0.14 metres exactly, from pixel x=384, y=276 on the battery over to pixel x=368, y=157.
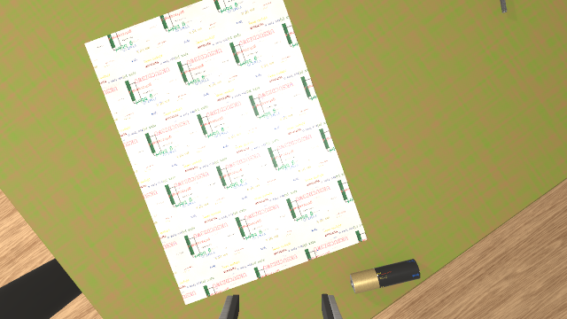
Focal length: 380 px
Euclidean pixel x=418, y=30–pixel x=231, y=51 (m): 0.222
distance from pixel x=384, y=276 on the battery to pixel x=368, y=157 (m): 0.14
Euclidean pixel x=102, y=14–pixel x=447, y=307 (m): 1.576
